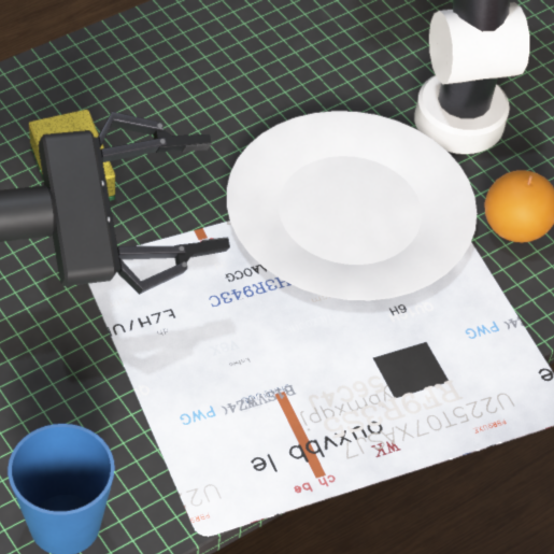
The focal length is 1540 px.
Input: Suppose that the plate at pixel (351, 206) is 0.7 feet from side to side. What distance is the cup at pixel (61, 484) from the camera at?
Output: About 3.8 feet.
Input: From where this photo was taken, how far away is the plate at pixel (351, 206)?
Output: About 4.4 feet.
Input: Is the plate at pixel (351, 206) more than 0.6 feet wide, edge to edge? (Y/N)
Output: Y.
